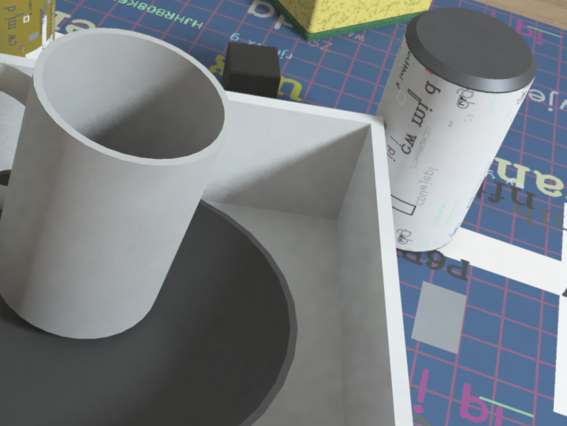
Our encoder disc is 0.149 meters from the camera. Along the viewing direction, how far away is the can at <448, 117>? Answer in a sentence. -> It's about 0.409 meters away.
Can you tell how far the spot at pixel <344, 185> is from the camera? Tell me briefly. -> Somewhere near 0.465 meters.
